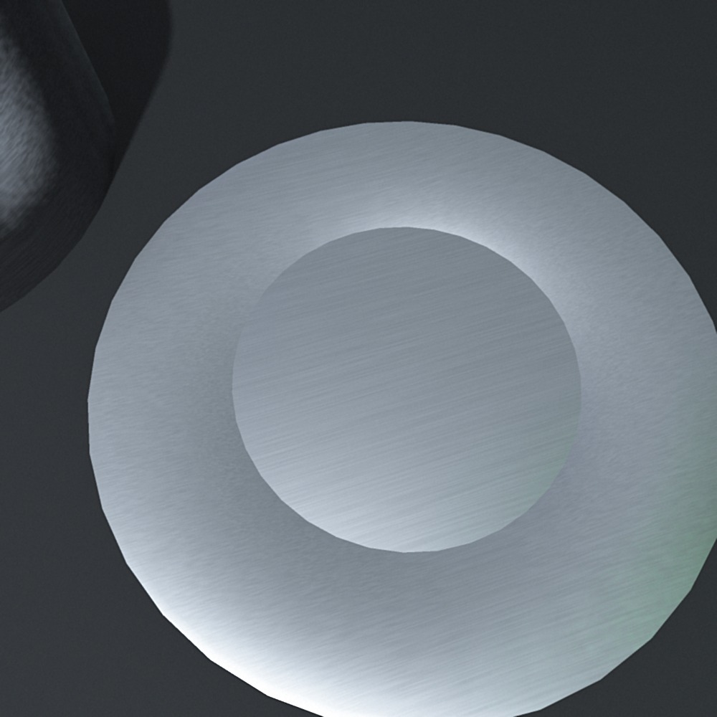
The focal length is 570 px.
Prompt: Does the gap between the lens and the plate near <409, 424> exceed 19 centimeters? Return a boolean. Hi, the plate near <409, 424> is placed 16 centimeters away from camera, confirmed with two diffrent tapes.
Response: false

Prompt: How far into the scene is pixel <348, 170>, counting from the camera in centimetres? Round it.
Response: 19 centimeters

